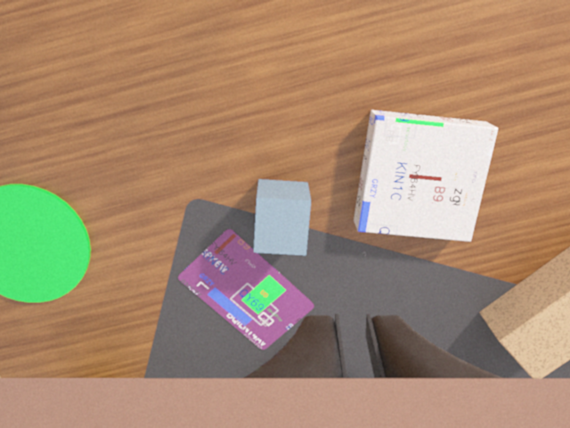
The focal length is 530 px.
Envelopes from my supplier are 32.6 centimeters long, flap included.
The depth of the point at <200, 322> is 39.1 centimeters.
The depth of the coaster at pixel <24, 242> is 36.3 centimeters.
